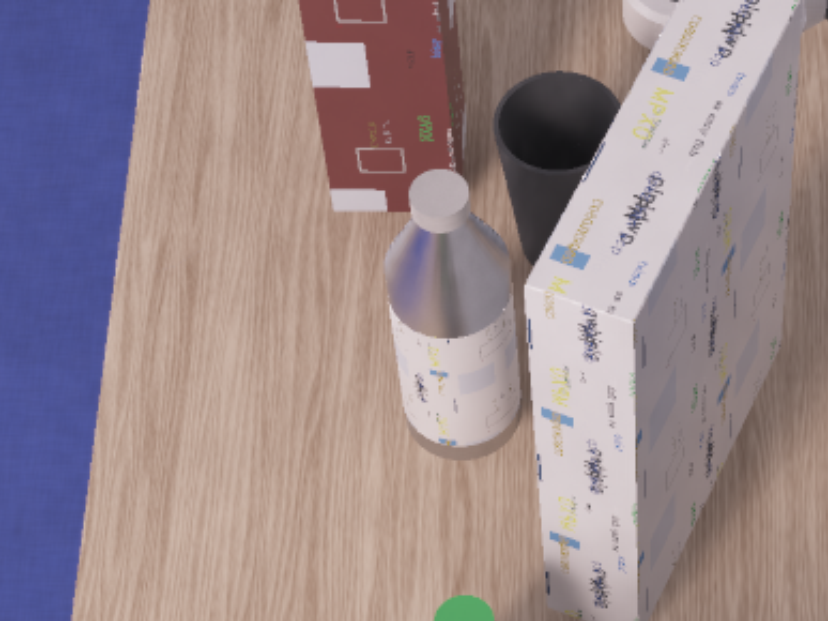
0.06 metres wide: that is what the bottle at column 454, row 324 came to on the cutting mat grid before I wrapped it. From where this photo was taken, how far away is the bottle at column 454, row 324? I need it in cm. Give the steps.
Real size: about 6.0 cm, as given
Edges: (391, 320), (513, 309)
Size in the image = sqrt((513 - 391)^2 + (320 - 309)^2) = 122 px
Focal length: about 2830 px
Depth = focal length * real size / size in the image = 2830 * 6.0 / 122 = 139.2 cm
